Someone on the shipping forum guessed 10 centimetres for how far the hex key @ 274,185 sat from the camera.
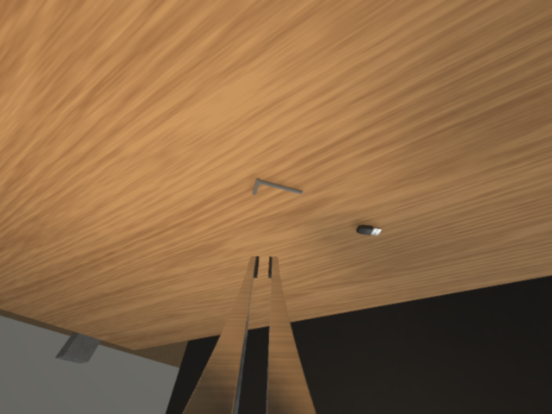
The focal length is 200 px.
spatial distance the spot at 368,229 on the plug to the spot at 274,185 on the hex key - 14.9 centimetres
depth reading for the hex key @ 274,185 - 23.4 centimetres
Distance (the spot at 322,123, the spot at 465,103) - 12.8 centimetres
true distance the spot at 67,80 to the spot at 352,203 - 31.4 centimetres
